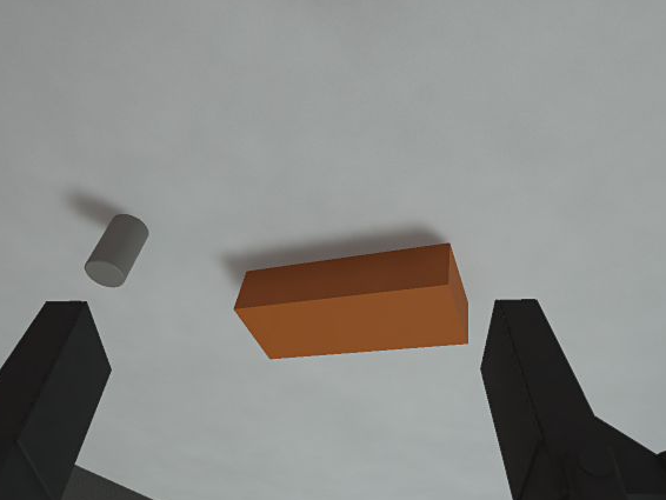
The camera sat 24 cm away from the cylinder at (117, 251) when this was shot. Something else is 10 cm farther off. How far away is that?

That comes to 34 cm.

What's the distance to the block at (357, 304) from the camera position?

The camera is 23.8 cm from the block at (357, 304).

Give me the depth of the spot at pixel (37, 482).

The depth is 9.9 cm.

